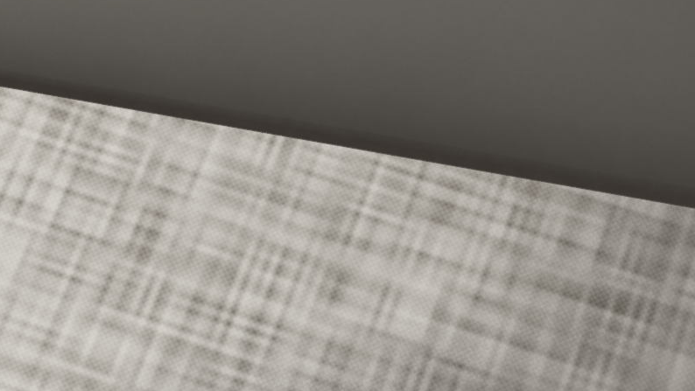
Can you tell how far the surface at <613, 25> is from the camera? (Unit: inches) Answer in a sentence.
The surface at <613, 25> sits 14.6 inches from the camera.
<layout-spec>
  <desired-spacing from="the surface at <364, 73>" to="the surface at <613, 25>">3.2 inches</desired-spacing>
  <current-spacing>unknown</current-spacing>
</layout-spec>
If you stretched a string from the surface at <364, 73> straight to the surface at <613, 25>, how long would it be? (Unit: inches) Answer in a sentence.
The direct distance between the surface at <364, 73> and the surface at <613, 25> works out to 1.8 inches.
